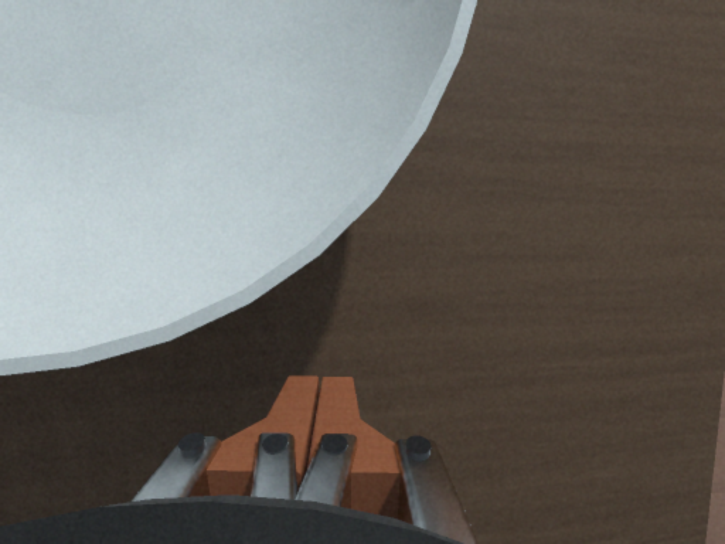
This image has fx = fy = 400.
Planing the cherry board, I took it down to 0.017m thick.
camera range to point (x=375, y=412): 0.137m.
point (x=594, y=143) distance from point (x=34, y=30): 0.172m.
